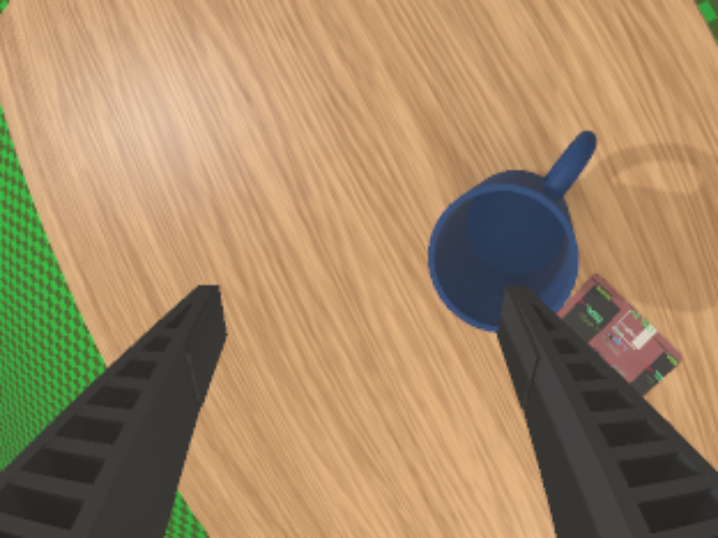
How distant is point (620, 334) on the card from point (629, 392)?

23 cm

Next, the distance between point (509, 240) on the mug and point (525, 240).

1 cm

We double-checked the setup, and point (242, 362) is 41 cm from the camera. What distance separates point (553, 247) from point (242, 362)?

26 cm

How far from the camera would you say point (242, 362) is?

41 cm

